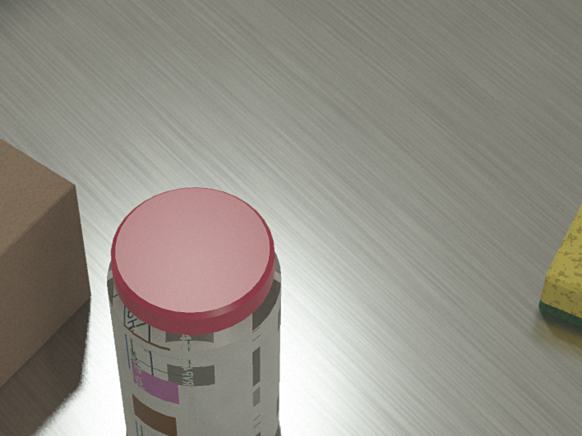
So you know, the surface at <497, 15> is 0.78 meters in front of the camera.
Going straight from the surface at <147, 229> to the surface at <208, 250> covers 0.022 meters.
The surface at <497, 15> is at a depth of 0.78 meters.
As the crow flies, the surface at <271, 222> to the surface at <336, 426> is 0.102 meters.
